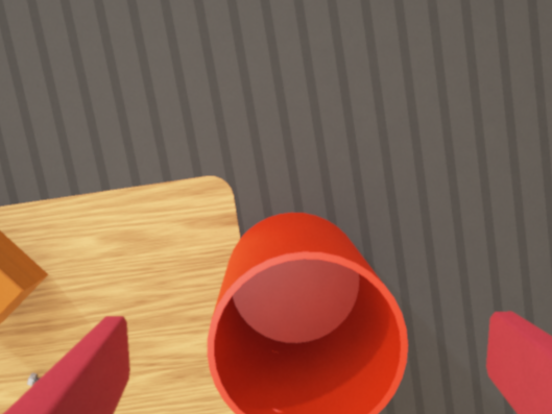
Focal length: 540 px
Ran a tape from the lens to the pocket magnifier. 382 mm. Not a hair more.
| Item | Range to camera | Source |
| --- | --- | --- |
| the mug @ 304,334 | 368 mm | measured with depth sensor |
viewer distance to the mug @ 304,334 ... 368 mm
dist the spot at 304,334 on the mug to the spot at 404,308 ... 71 mm
